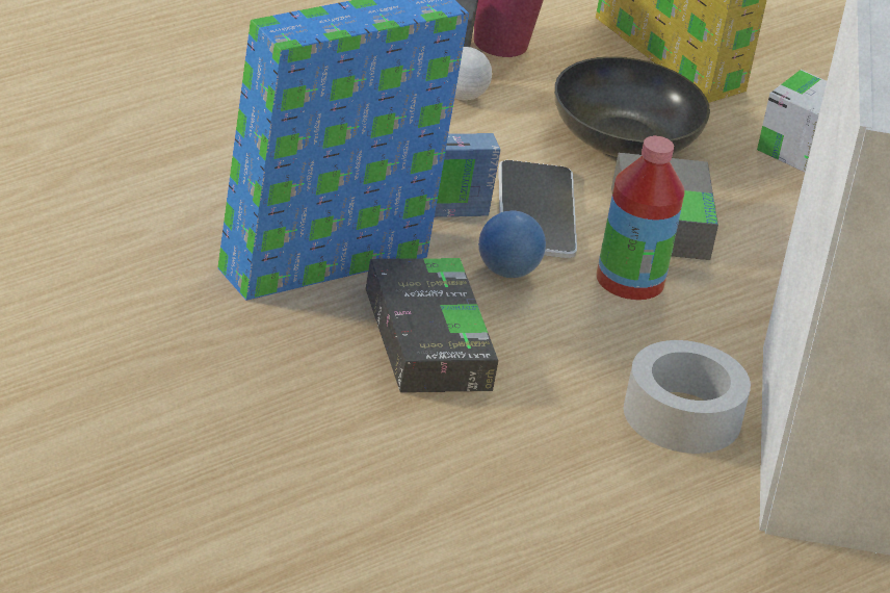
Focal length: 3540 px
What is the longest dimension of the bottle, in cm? 17 cm
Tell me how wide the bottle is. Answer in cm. 7 cm
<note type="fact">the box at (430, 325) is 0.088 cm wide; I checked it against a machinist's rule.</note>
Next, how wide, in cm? I think there's been a mix-up: it looks like 10 cm, not 0.088 cm.
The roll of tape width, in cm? 11 cm
